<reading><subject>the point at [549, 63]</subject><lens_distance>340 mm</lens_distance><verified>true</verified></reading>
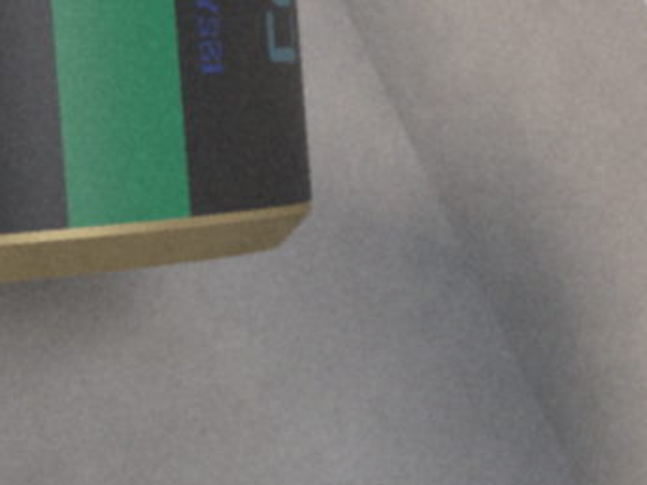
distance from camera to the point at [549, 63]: 340 mm
